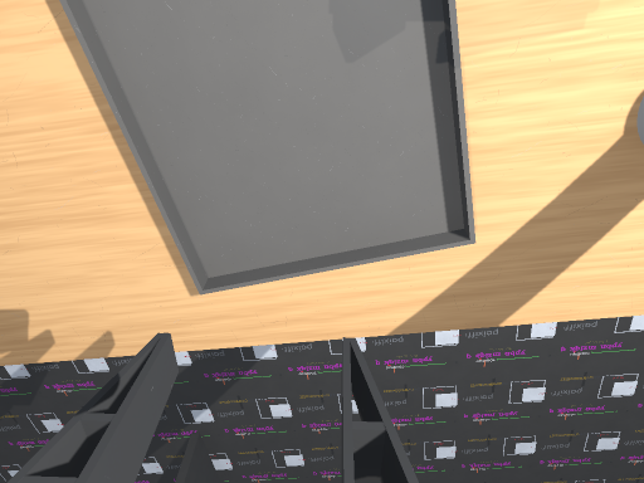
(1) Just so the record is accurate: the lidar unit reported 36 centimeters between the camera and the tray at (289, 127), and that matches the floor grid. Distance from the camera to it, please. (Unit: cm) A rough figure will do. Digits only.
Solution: 36
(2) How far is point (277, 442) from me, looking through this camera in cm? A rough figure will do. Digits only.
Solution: 158
